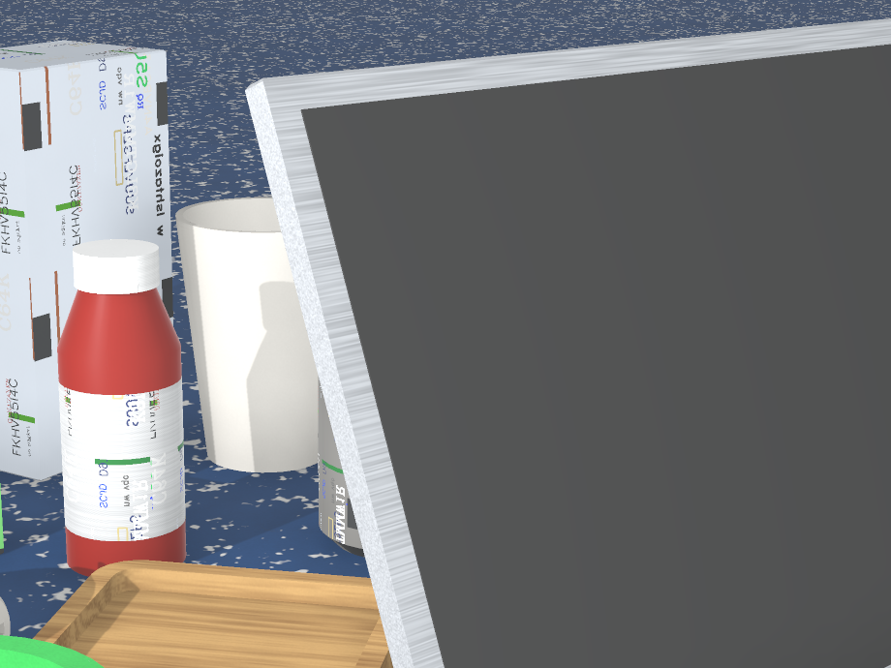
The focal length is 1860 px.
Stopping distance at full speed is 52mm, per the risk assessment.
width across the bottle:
43mm
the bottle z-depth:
650mm
